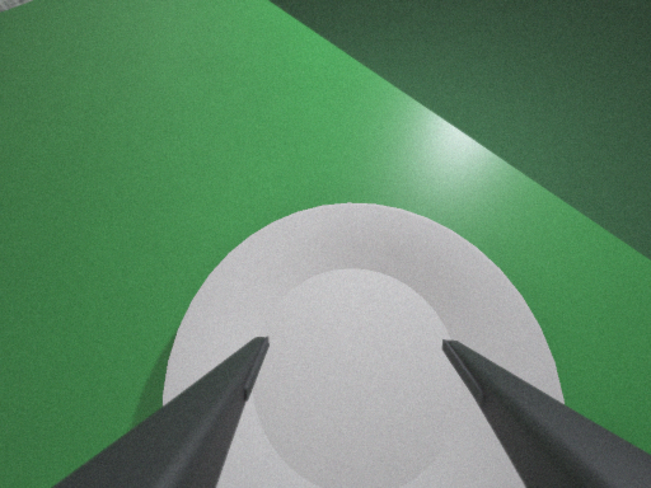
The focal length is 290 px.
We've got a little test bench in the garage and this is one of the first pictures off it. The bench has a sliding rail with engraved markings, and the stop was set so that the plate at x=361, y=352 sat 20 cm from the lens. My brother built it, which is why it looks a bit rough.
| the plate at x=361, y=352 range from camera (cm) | 20 |
